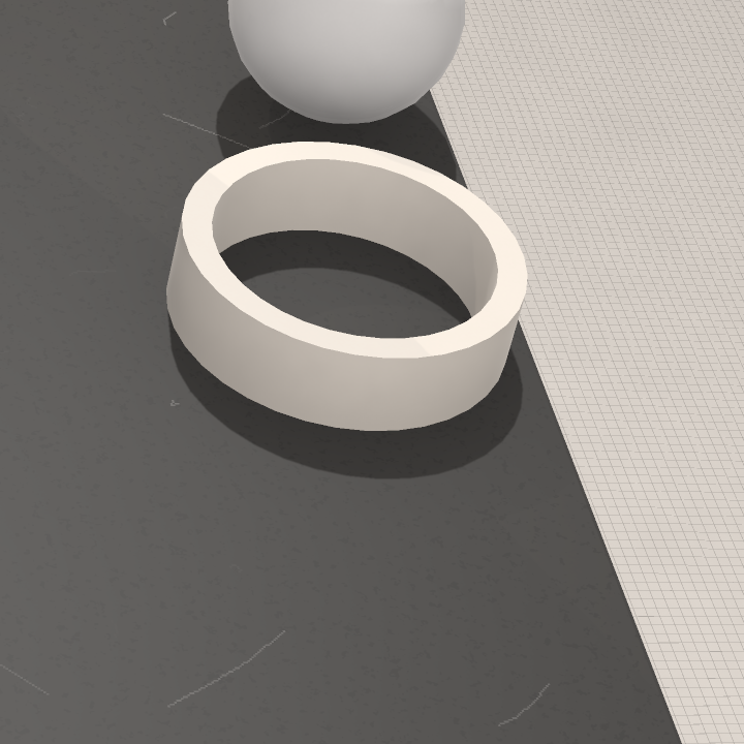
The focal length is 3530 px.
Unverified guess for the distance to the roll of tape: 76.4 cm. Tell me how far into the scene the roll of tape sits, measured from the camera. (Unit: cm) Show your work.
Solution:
Actual size ≈ 9.0 cm
Edge pixels: (174, 248), (515, 324)
Apparent size = √((515 - 174)² + (324 - 248)²) = 349 px
Depth = focal length · actual size / apparent size = 3530 · 9.0 / 349 = 91.0 cm
